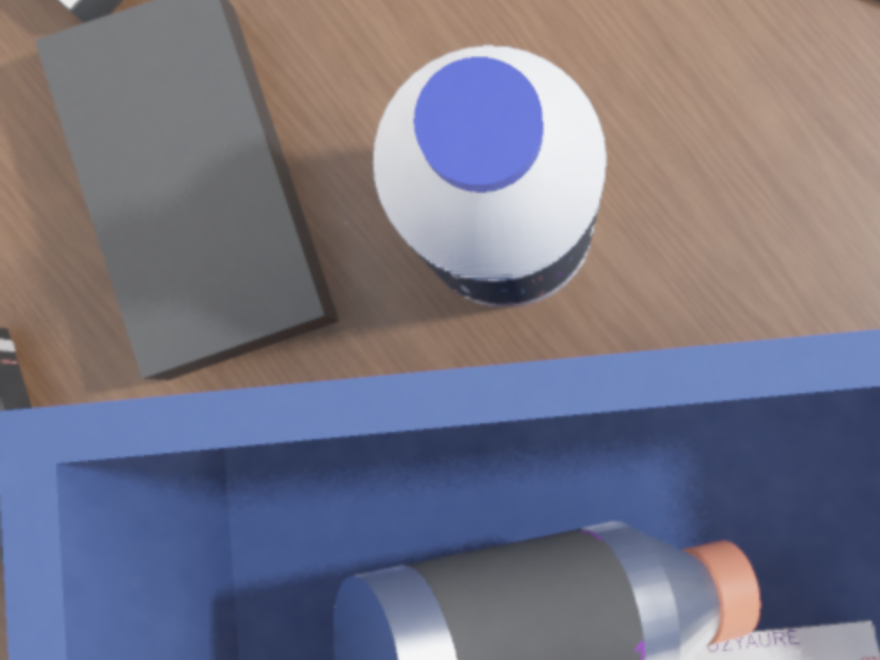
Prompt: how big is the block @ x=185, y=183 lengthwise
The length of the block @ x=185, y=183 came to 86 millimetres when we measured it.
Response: 86 millimetres.

